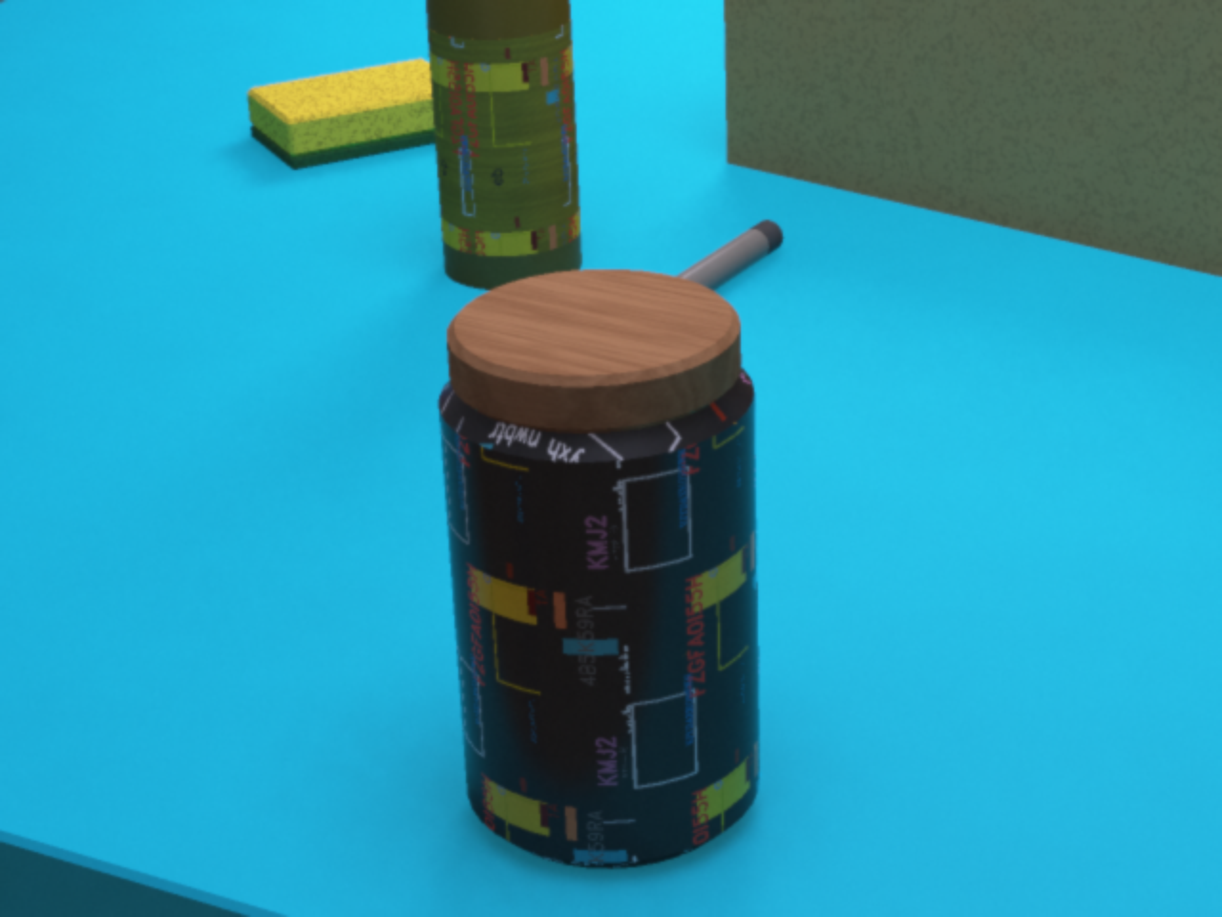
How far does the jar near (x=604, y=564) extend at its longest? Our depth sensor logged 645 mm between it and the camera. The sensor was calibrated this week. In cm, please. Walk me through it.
Depth = 64.5 cm (your figure)
Edges: (595, 270), (604, 867)
Size in pixels = sqrt((604 - 595)^2 + (867 - 270)^2) = 597 px
Focal length ≈ 2530 px
True size = depth * size in pixels / focal length = 64.5 * 597 / 2530 = 15.2 cm
